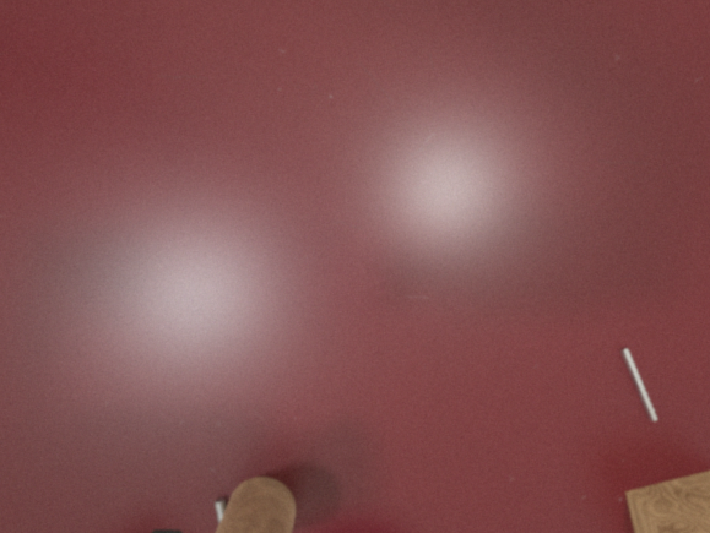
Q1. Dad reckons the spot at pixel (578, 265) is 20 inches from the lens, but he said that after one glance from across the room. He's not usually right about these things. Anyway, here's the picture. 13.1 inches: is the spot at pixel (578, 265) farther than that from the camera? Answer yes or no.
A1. no

